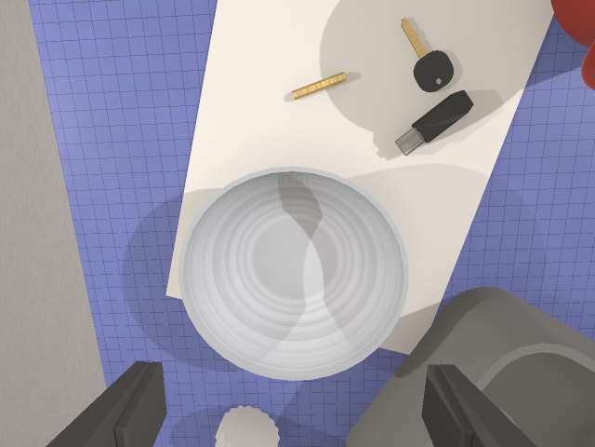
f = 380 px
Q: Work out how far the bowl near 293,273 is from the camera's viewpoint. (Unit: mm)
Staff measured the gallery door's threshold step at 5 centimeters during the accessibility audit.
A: 283 mm.
